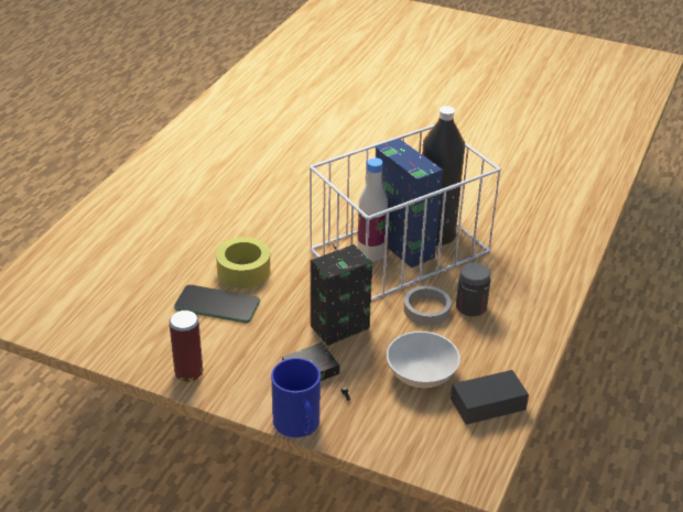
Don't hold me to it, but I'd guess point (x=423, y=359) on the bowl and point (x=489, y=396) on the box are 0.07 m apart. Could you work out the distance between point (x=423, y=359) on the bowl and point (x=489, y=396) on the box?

0.17 m

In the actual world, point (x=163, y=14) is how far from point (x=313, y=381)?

3.06 m

